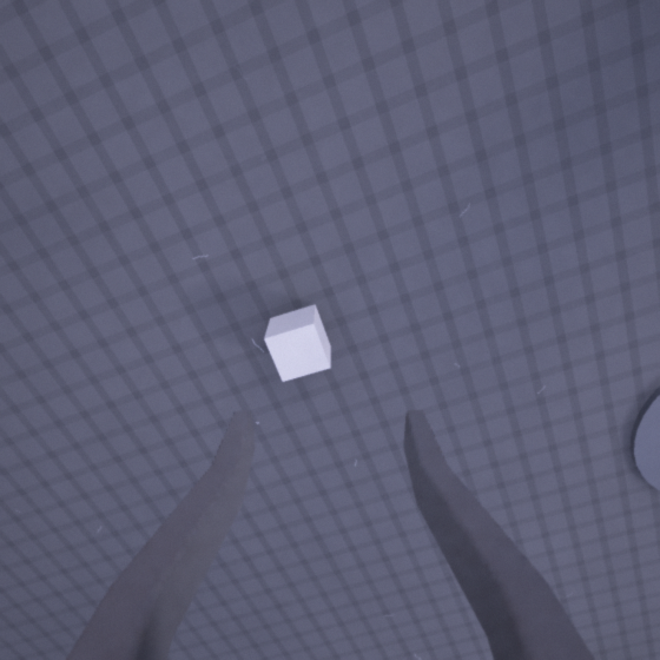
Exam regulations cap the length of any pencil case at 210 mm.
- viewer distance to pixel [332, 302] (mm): 236
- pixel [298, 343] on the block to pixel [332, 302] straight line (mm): 31
